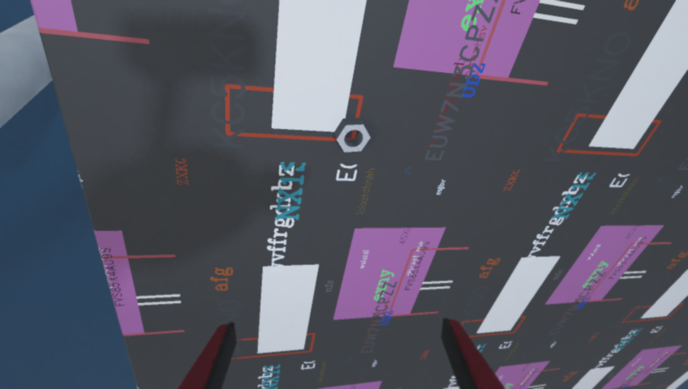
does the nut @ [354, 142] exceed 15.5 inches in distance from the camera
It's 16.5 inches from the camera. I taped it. Yes.
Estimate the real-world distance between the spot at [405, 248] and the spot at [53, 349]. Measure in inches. 86.7
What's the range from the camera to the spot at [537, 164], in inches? 19.9
